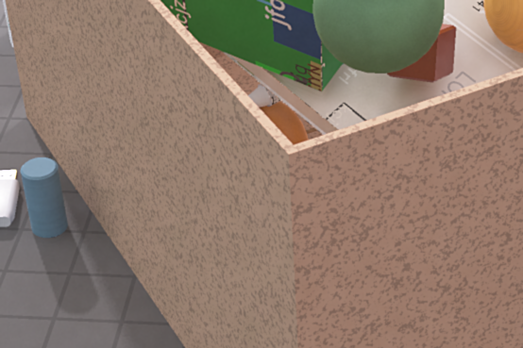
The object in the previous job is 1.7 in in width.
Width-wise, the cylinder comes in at 0.8 in.
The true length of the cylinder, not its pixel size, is 2 in.
